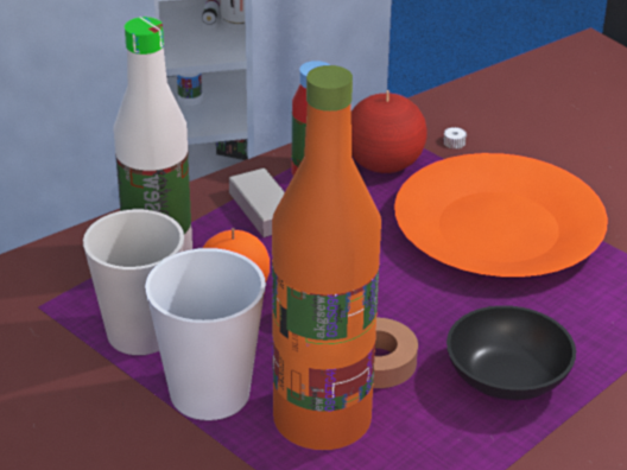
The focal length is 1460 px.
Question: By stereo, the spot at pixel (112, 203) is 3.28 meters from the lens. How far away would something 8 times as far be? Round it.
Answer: 26.24 meters

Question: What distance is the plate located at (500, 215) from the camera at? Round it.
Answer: around 1.78 meters

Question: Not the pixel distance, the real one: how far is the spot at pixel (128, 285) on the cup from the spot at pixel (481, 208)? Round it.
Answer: around 0.5 meters

